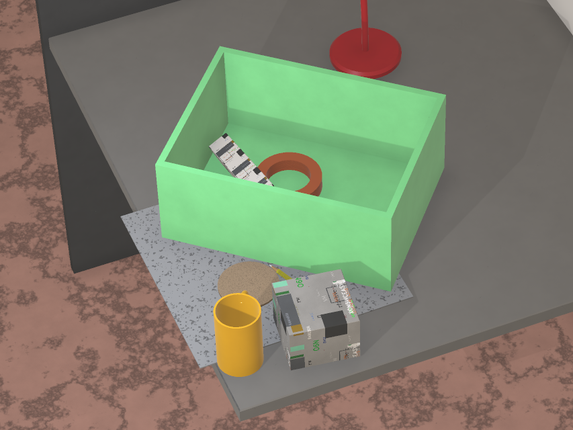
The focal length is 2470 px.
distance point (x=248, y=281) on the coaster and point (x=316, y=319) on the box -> 0.21 meters
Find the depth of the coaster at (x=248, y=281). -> 4.03 meters
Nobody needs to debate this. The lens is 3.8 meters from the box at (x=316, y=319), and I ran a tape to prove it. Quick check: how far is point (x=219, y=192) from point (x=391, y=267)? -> 0.3 meters
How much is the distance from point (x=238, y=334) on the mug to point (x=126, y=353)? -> 0.96 meters
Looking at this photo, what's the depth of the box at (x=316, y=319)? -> 3.8 meters
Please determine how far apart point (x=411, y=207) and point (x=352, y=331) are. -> 0.26 meters
